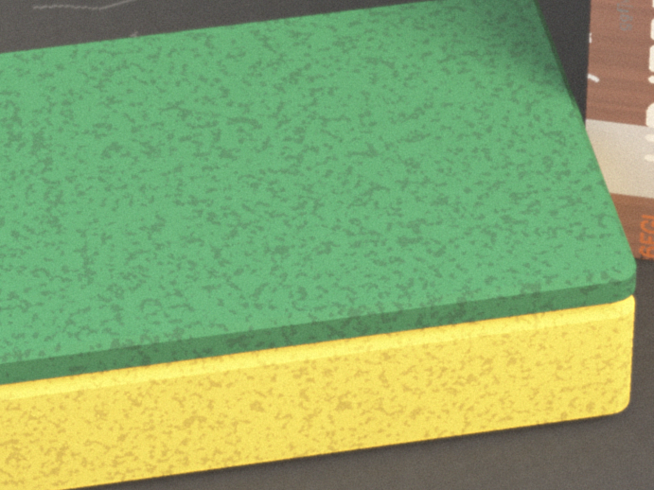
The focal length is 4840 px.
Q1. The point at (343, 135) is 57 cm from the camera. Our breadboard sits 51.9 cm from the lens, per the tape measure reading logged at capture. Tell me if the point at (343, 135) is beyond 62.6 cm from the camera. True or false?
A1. False.

